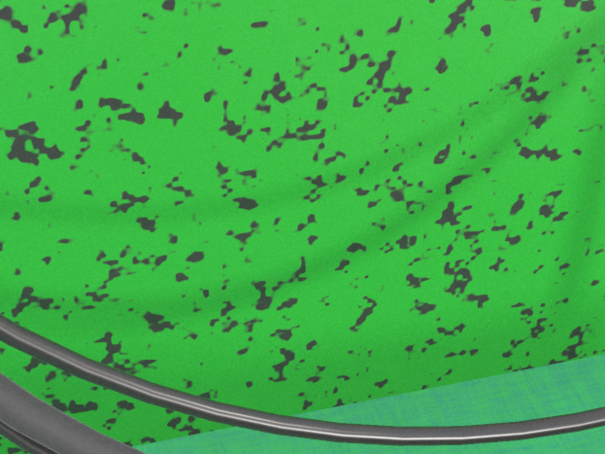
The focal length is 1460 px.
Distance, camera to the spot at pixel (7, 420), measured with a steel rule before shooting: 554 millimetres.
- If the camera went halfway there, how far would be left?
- 277 millimetres
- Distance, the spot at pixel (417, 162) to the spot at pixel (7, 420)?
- About 354 millimetres
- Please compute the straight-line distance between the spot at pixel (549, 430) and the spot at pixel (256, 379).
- About 319 millimetres
